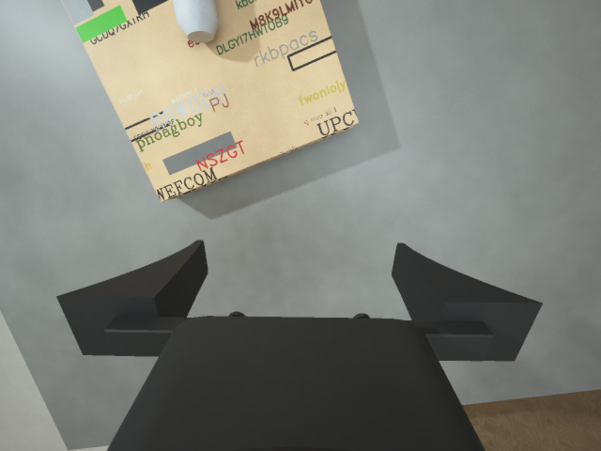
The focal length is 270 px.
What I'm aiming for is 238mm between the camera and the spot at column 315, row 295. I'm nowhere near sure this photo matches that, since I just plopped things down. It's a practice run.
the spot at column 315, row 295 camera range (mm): 235
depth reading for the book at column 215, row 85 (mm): 177
